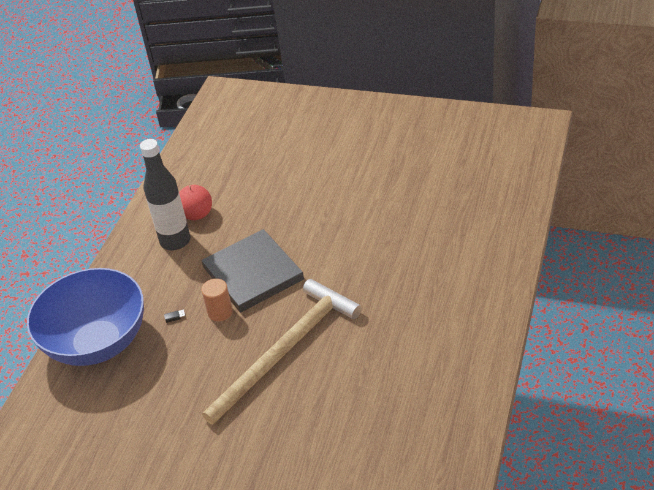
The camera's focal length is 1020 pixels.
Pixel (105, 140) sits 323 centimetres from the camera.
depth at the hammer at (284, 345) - 153 centimetres
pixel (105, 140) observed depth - 323 centimetres
